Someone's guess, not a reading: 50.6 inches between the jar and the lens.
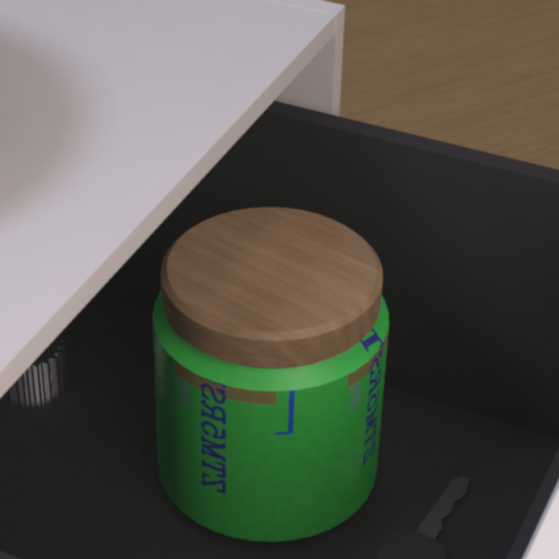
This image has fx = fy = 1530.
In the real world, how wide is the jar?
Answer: I'd put it at 3 inches.
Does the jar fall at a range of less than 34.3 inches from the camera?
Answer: Yes
